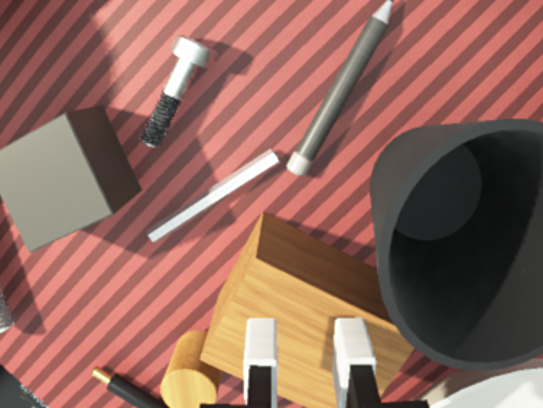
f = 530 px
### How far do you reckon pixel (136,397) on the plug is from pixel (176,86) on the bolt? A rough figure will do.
0.16 metres

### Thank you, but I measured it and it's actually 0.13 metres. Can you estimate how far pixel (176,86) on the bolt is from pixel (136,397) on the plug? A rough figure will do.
0.13 metres

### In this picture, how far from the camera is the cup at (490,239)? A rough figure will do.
0.17 metres

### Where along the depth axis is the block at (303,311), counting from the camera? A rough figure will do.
0.15 metres

